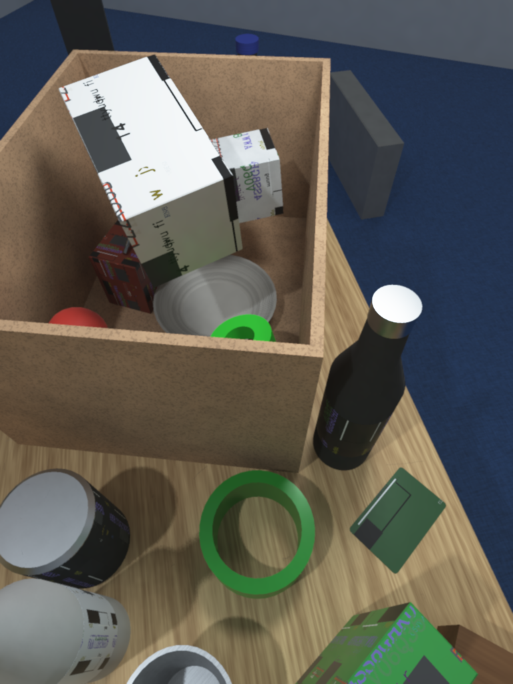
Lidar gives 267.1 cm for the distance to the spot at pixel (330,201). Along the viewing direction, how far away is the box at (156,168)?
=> 44.5 cm
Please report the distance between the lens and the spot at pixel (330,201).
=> 267.1 cm
